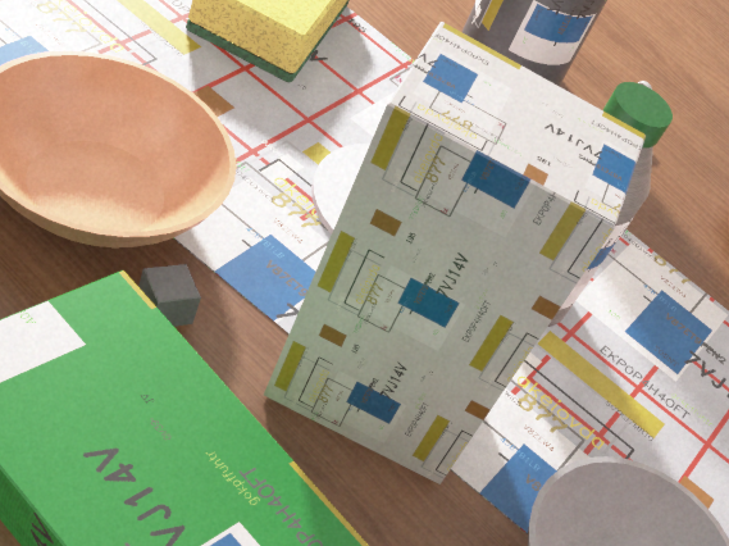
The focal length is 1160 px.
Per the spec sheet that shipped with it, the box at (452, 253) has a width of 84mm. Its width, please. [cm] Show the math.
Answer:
True span = 8.4 cm (given)
So the width is 8.4 cm.
